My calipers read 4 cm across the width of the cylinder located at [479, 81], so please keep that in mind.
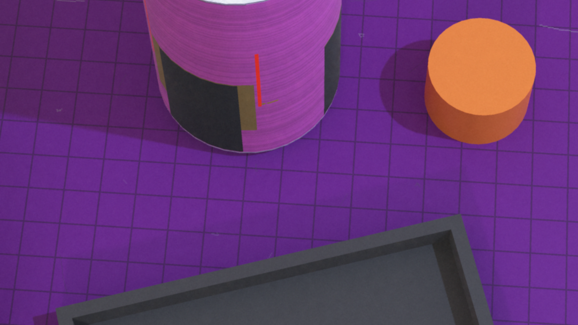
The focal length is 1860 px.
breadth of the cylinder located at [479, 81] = 4 cm
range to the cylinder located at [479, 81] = 70 cm
